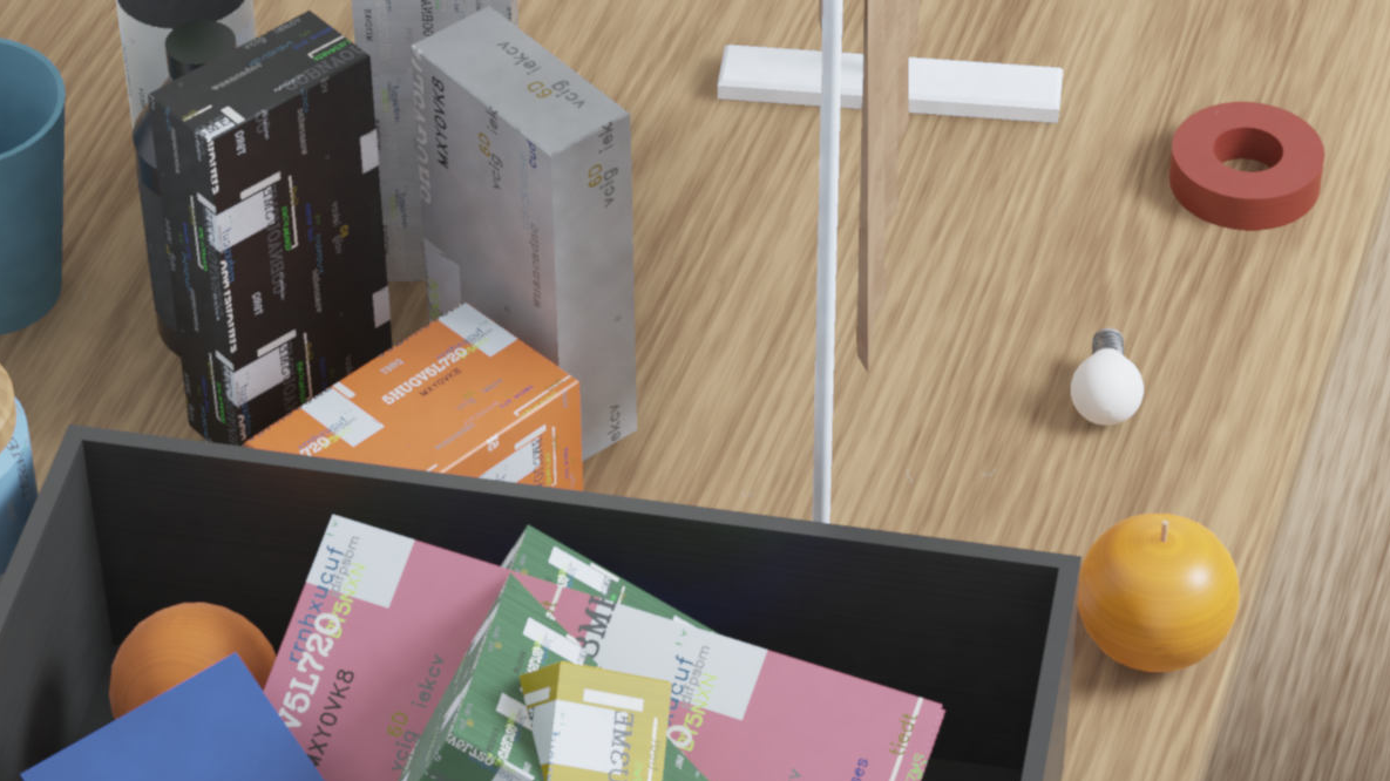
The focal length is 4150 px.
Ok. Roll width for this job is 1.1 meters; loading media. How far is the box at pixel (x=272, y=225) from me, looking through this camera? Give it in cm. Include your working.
Actual span ~ 9.2 cm
Opposite edges: (167, 242), (381, 215)
Apparent span = sqrt((381 - 167)**2 + (242 - 215)**2) = 216 px
Depth = focal length * actual span / apparent span = 4150 * 9.2 / 216 = 176.8 cm
